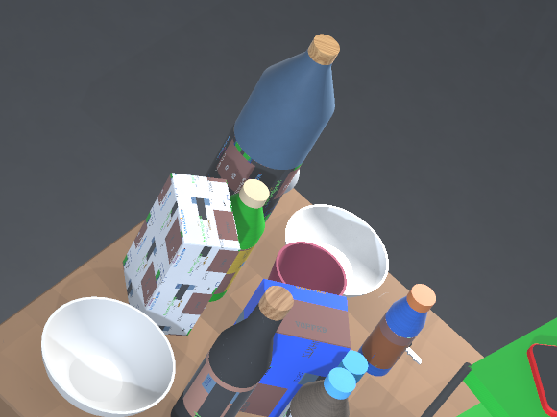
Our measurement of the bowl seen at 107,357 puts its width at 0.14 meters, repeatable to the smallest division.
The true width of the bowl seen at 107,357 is 0.14 meters.
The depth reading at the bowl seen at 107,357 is 1.9 meters.
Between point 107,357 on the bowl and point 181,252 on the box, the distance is 0.16 meters.
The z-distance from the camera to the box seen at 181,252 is 1.84 meters.
